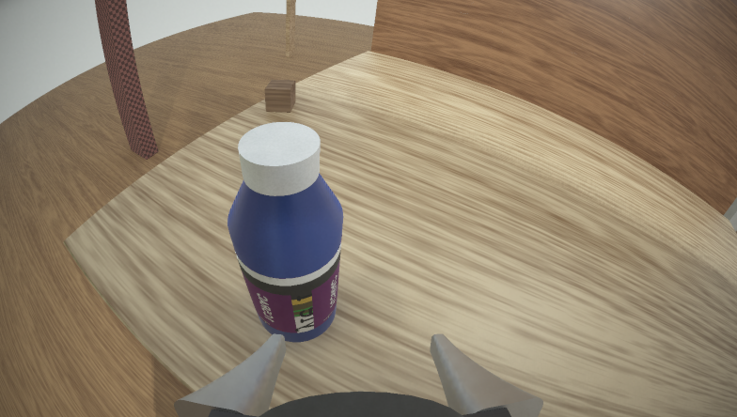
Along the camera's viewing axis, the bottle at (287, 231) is 112 millimeters out.
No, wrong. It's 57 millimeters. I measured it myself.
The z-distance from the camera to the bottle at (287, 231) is 57 millimeters.
